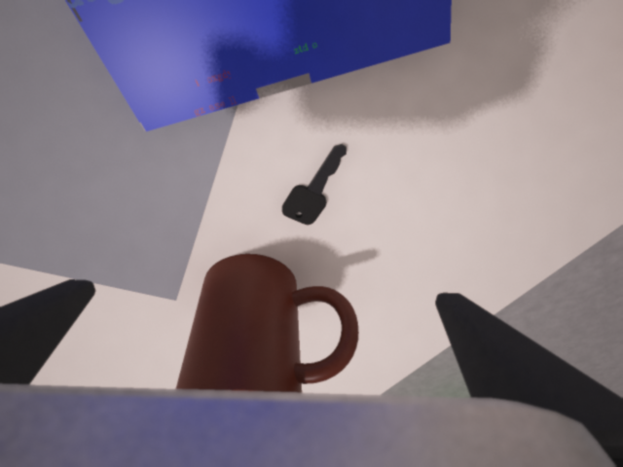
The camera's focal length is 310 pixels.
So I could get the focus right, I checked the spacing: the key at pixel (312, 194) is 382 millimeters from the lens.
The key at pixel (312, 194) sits 382 millimeters from the camera.
